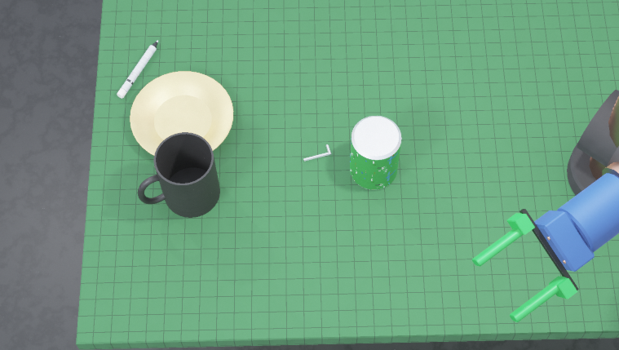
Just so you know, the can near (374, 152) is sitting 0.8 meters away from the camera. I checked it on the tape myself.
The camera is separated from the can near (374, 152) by 0.8 meters.
